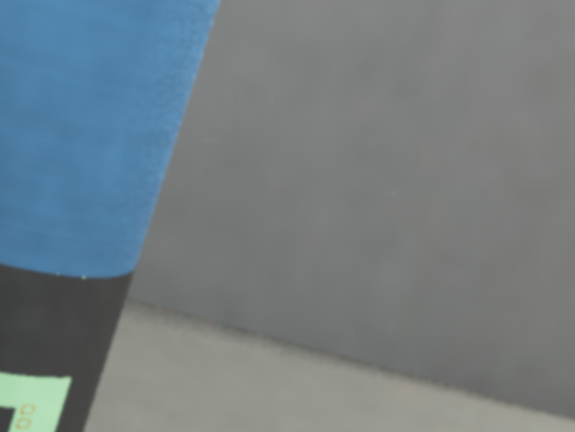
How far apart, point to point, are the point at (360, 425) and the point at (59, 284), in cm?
59.4 centimetres
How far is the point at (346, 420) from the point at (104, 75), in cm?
61.4 centimetres
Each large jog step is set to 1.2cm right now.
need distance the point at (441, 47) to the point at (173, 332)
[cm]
20.1 centimetres
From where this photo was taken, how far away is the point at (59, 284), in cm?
58.3 centimetres
